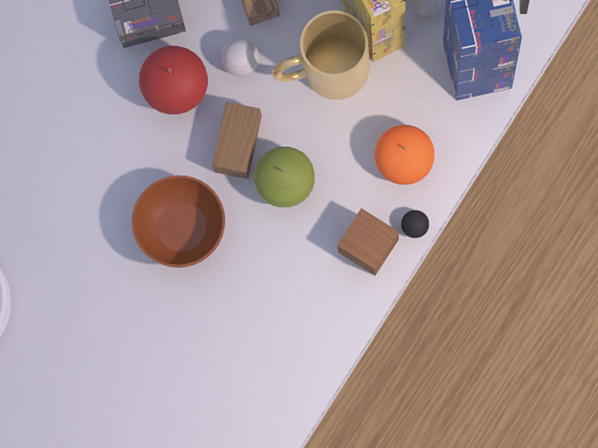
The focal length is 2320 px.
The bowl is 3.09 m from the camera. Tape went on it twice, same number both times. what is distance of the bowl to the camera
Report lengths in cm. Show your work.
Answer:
Distance = 309.0 cm, as given
So the depth is 309.0 cm.
